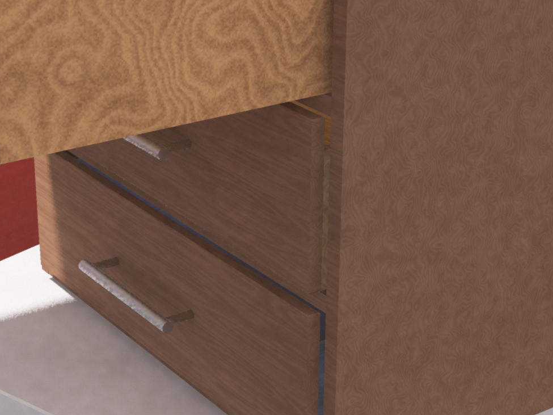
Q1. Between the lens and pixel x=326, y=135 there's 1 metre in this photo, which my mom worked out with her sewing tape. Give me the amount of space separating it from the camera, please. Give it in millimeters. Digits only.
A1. 1000

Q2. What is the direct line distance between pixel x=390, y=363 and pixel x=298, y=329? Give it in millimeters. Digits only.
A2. 58

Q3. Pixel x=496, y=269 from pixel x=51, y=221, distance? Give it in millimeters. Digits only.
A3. 357

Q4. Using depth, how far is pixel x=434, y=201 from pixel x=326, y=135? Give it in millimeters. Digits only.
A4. 231

